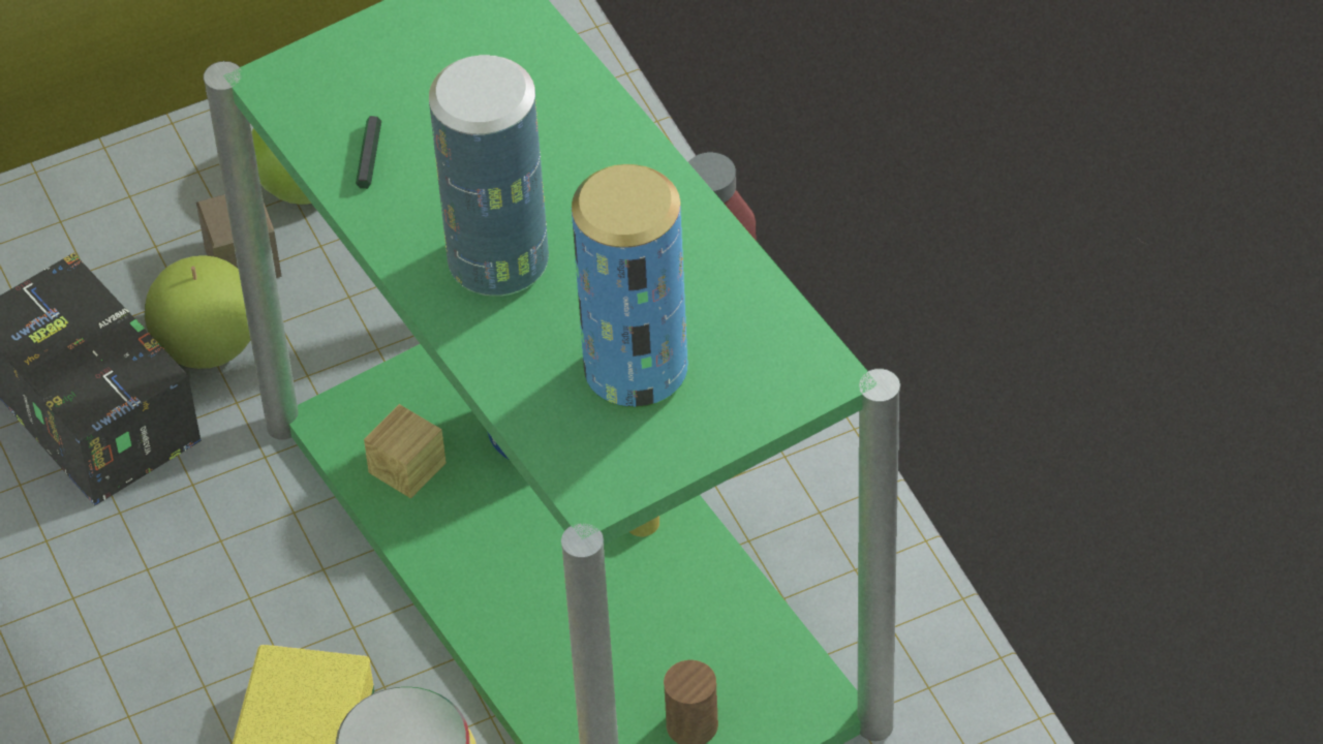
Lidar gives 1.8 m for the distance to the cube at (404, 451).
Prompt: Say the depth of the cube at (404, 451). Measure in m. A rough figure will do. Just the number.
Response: 1.8

